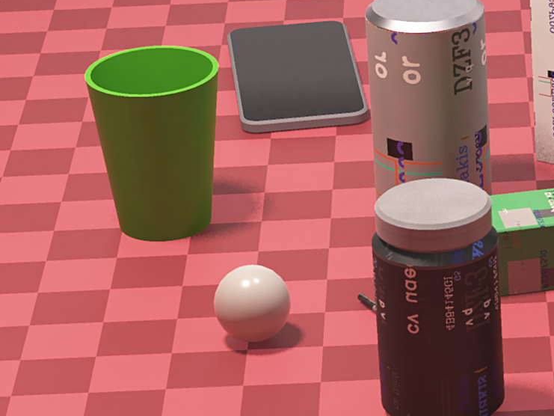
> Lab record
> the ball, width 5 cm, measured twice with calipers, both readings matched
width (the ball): 5 cm
